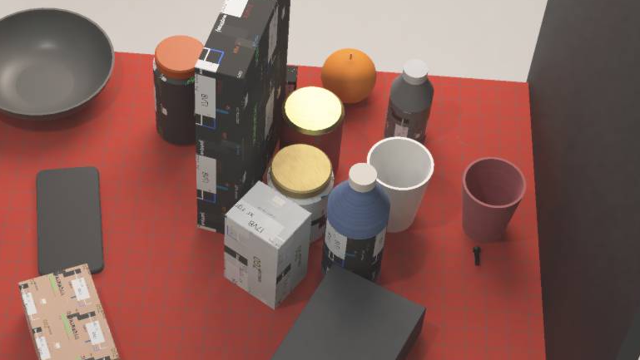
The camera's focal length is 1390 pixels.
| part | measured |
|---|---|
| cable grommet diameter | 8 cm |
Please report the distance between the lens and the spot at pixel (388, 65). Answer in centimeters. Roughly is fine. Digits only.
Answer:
304
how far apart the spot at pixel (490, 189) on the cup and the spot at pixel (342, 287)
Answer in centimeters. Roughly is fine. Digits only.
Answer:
24
